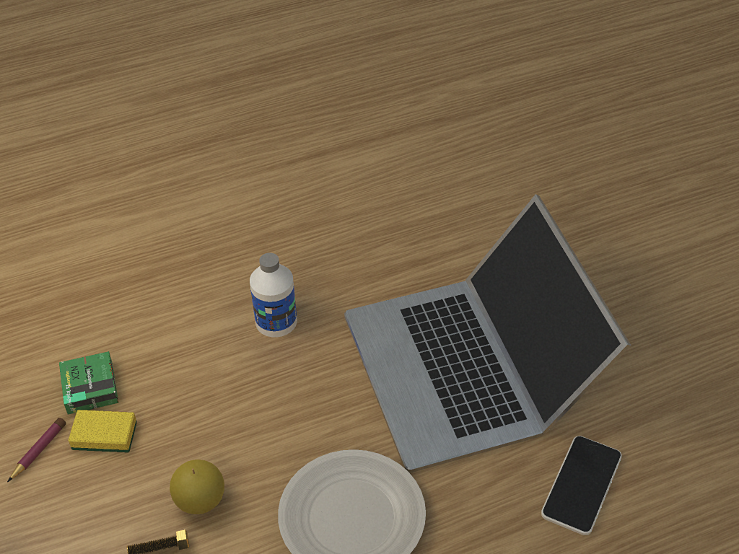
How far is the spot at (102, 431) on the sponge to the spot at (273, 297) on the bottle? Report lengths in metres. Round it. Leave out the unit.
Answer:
0.3
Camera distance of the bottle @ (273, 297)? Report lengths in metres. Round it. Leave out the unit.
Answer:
1.7
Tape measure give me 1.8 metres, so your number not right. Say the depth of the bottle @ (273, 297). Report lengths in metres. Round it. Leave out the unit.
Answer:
1.8
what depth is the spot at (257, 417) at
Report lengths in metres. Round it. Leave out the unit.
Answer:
1.8
